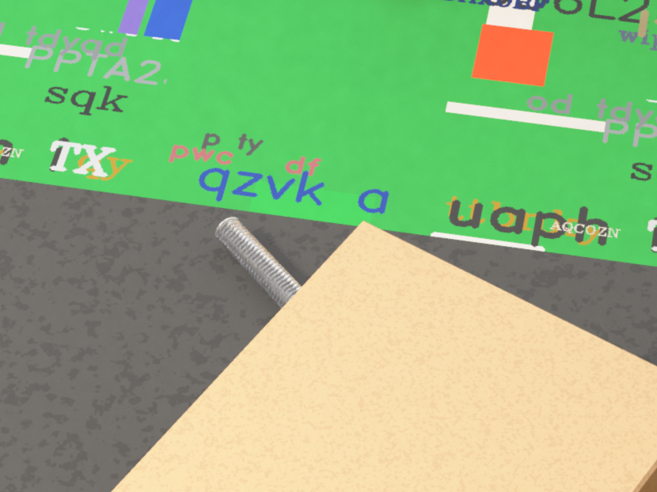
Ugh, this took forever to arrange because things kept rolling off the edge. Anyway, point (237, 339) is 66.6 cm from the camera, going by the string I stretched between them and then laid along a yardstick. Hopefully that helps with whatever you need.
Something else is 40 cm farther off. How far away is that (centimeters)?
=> 106.6 cm
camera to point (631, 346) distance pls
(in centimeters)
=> 66.5 cm
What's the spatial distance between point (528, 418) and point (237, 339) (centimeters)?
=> 14.8 cm
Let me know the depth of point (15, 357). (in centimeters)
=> 66.1 cm
